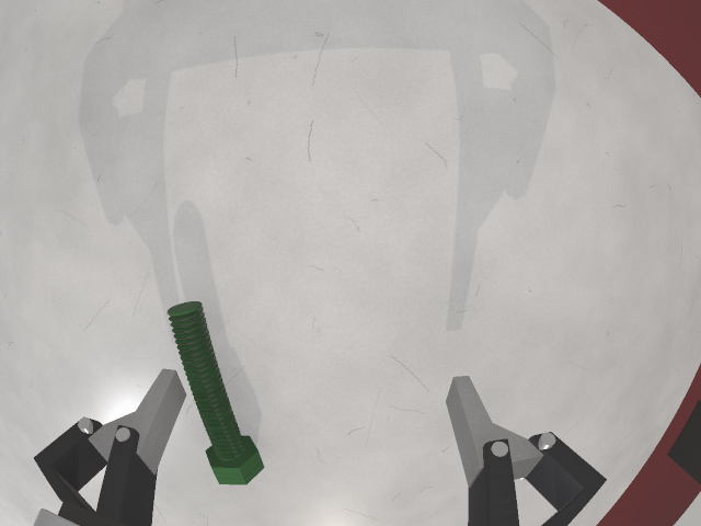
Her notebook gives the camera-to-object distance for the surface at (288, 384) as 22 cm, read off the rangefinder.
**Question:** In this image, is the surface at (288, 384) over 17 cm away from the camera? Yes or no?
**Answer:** Yes

